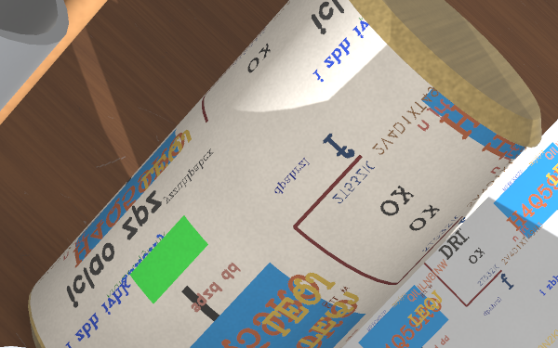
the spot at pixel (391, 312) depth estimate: 58.8 centimetres
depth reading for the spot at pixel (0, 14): 48.1 centimetres
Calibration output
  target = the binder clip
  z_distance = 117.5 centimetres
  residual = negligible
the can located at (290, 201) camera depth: 48.9 centimetres
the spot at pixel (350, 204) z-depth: 48.8 centimetres
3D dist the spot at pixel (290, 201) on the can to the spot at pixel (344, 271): 2.2 centimetres
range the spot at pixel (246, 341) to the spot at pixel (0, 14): 9.5 centimetres
